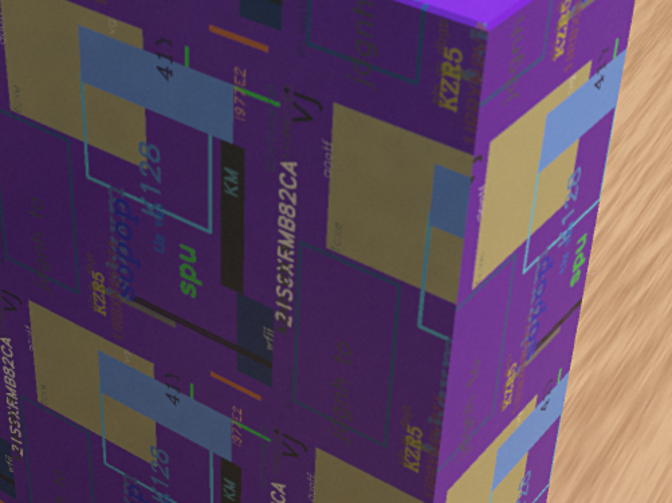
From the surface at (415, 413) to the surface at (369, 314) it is 0.02 m.
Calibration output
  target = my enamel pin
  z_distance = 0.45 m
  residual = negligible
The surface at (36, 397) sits 0.35 m from the camera.
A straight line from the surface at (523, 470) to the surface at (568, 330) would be 0.03 m long.
